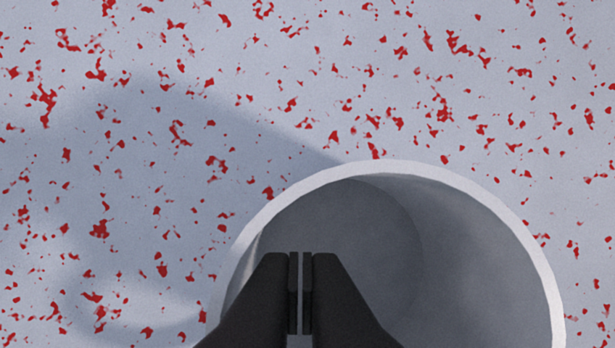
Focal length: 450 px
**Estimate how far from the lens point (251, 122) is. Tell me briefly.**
It's about 20 cm away.

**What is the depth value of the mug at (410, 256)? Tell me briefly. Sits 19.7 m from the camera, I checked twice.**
That 19.7 m doesn't fit this picture. I'd estimate 19.7 cm.

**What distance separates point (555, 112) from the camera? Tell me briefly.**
I'd estimate 20.5 cm.

